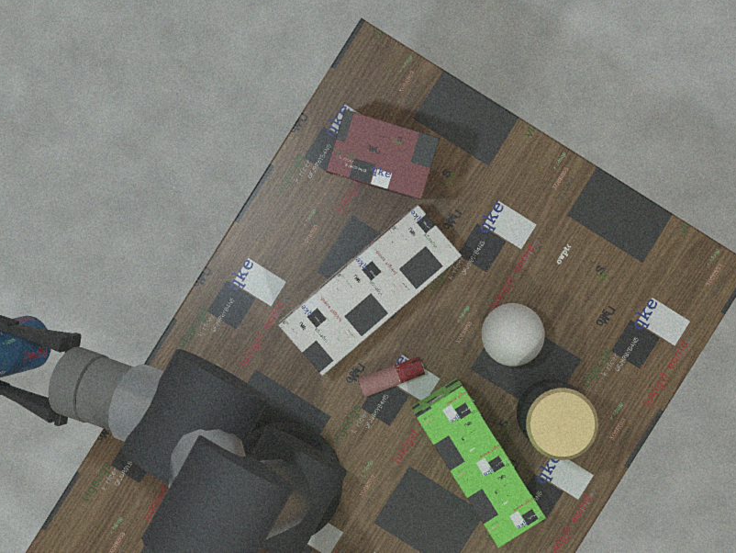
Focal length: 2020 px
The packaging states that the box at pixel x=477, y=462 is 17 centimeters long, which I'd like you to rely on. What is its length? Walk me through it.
Actual span = 17.0 cm (given)
Answer: 17.0 cm
